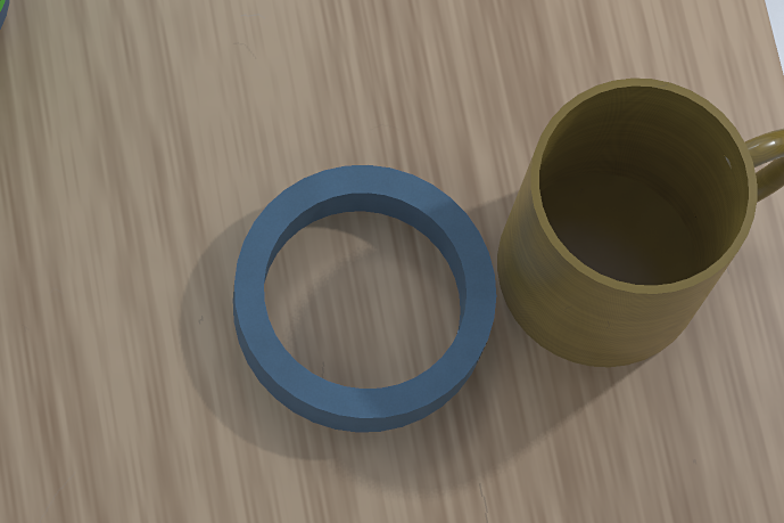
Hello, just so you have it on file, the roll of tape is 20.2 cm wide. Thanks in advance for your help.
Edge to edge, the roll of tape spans 20.2 cm.
